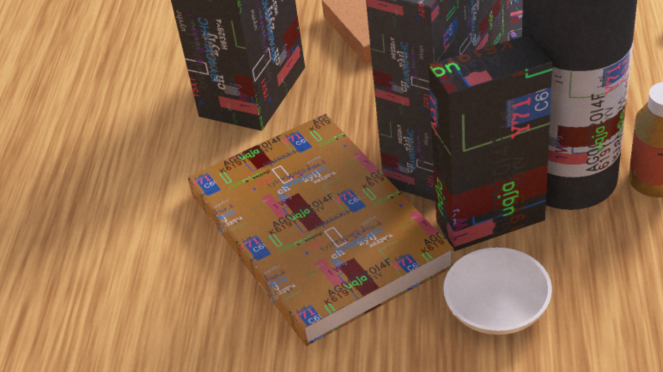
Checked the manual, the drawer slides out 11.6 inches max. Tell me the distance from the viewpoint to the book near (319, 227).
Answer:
about 38 inches
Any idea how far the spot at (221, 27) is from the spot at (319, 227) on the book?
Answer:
about 7.9 inches
